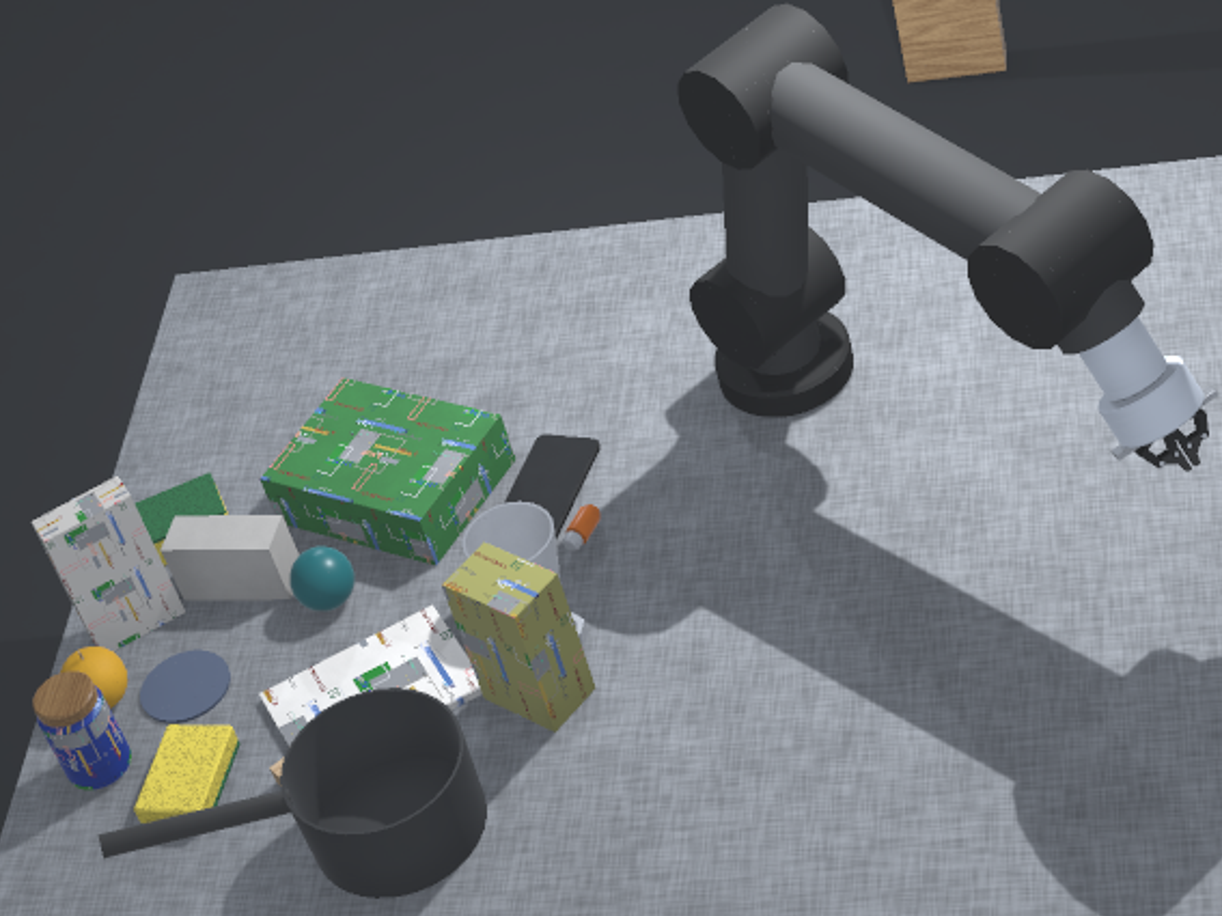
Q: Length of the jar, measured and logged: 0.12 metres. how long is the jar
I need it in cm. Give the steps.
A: Real size ≈ 12.0 cm, as given
There's nothing to calculate: the length is 12.0 cm.
